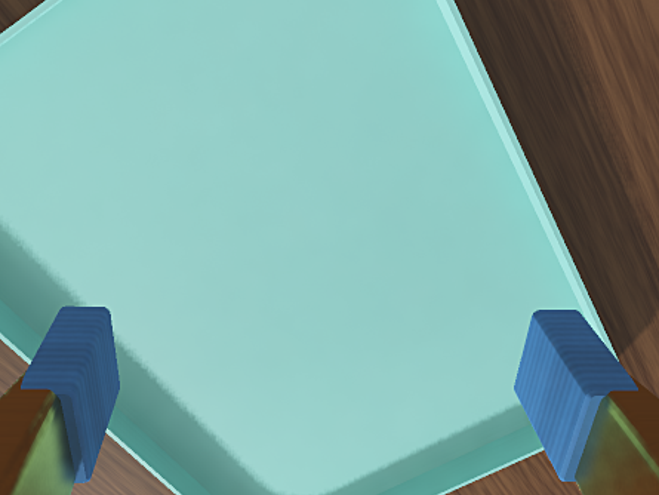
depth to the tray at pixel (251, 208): 8.9 inches
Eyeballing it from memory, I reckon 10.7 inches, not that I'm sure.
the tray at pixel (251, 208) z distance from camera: 8.9 inches
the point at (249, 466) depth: 11.6 inches
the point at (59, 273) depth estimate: 9 inches
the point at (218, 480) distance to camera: 11.7 inches
